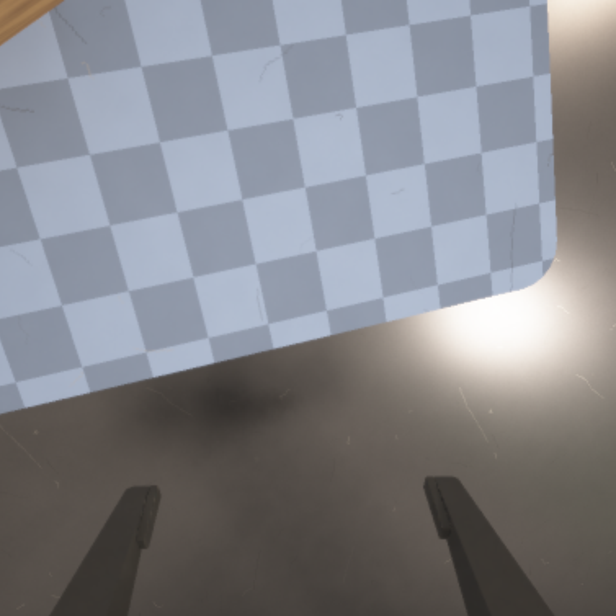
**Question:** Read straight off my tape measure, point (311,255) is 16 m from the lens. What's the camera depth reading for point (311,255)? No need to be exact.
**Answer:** That 16 m doesn't fit this picture. I'd estimate 16 centimeters.

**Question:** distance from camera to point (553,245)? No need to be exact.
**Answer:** about 18 centimeters

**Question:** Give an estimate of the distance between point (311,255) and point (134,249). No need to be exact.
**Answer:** about 6 centimeters

